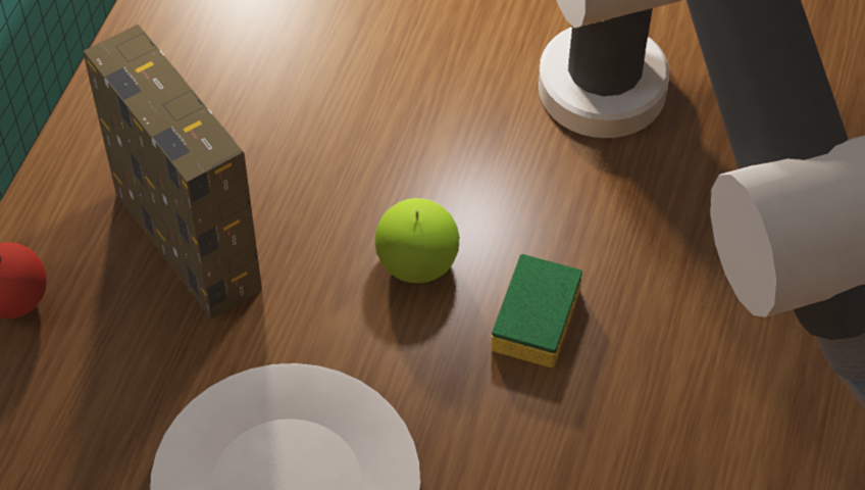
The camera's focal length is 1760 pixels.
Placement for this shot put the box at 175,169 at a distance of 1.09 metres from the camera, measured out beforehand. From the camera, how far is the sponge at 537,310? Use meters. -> 1.19 metres.
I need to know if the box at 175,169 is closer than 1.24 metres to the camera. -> yes
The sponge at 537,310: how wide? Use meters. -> 0.05 metres
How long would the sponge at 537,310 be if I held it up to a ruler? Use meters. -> 0.07 metres end to end.
